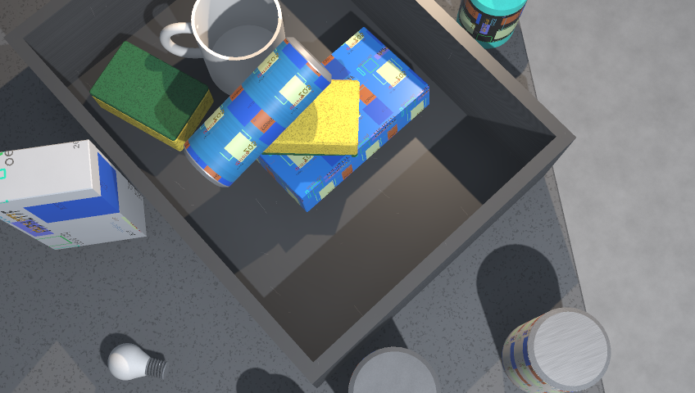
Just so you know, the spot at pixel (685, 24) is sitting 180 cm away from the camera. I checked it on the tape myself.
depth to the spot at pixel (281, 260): 81.5 cm.
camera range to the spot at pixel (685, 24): 180 cm.
